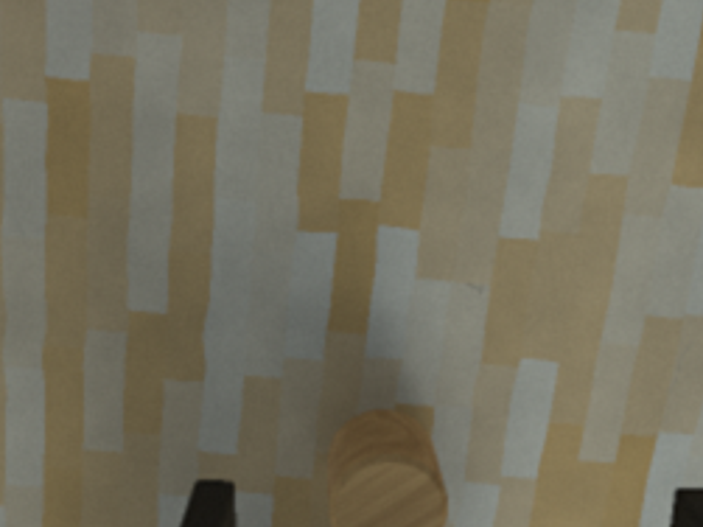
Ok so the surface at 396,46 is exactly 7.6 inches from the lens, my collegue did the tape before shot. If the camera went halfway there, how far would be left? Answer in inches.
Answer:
Going by the figure you gave, it's 3.8 inches.
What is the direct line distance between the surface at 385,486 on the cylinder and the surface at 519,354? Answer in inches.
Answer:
It comes to 1.8 inches.
